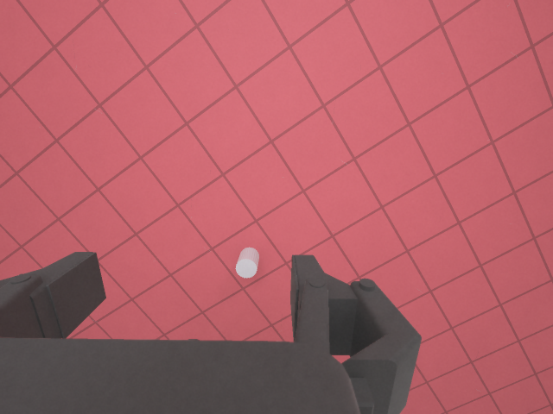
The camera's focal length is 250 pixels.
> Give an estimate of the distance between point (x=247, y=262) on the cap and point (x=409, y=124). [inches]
7.9 inches.
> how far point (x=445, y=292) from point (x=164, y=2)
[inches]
15.5 inches.
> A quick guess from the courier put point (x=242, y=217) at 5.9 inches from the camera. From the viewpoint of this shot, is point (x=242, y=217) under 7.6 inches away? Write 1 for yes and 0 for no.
0
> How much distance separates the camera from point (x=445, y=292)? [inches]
10.9 inches.
